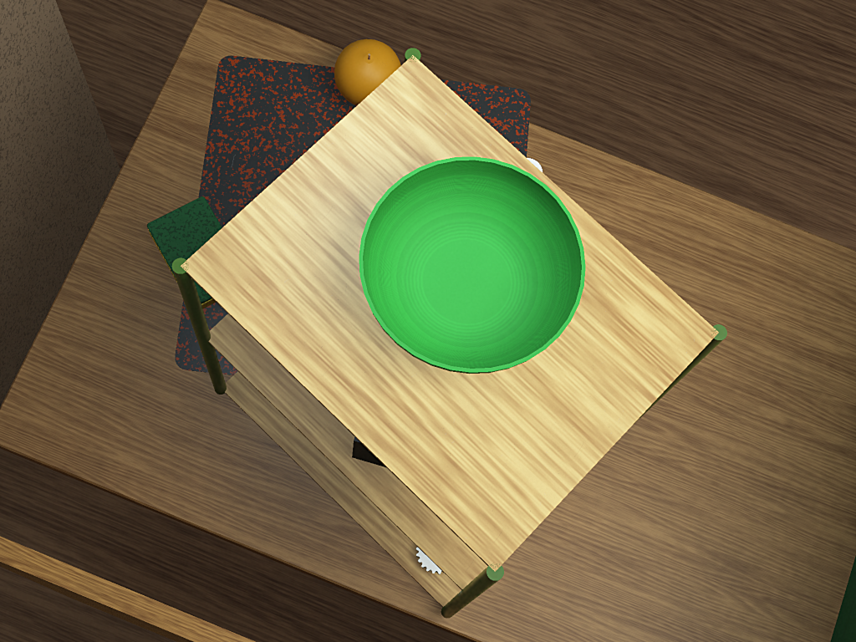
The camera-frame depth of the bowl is 1074 mm.
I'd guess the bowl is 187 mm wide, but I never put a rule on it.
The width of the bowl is 172 mm.
